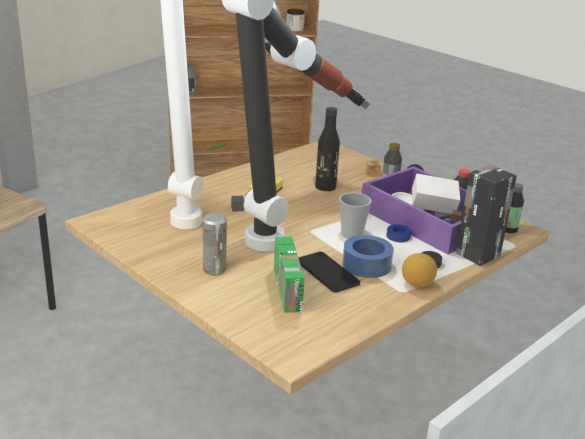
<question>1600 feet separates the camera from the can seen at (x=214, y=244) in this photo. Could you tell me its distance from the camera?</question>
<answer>About 5.4 feet, going by the photo. Is 1600 feet a typo?</answer>
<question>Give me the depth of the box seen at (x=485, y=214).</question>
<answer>About 5.7 feet.</answer>
